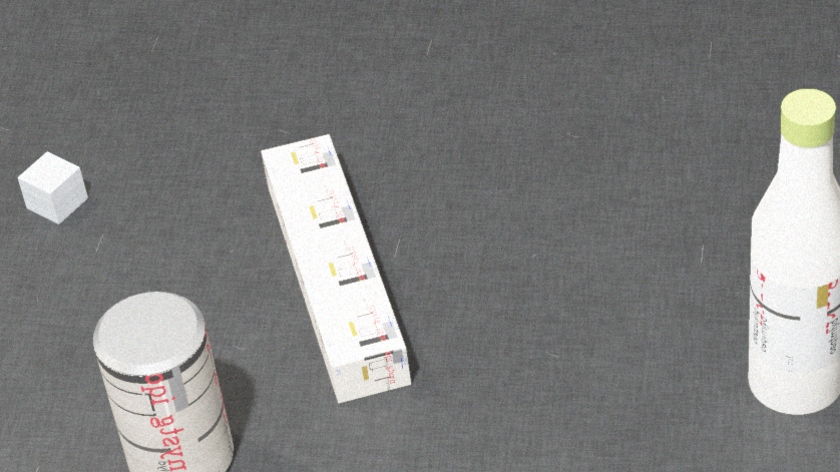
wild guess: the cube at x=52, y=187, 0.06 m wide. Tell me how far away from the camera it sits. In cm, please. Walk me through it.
Physical span ≈ 4.5 cm
Edge pixels: (29, 209), (76, 166)
Apparent span = sqrt((76 - 29)^2 + (209 - 166)^2) = 64 px
Focal length ≈ 2350 px
Depth = focal length * physical span / apparent span = 2350 * 4.5 / 64 = 165.2 cm
